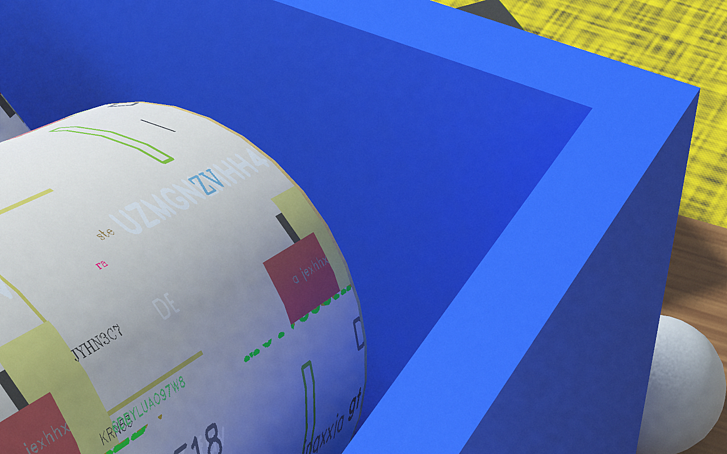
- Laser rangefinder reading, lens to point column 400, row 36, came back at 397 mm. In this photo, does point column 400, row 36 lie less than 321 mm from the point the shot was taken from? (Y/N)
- N.
